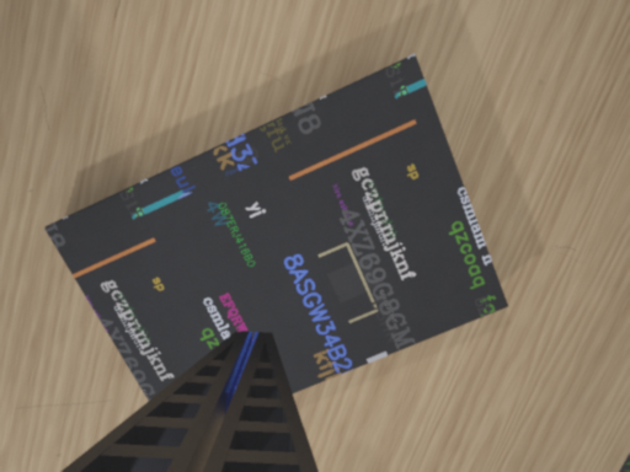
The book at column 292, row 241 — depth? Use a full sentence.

Measured from the camera, the book at column 292, row 241 is 0.225 m away.

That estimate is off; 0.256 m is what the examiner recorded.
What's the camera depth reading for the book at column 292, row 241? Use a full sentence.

Measured from the camera, the book at column 292, row 241 is 0.256 m away.

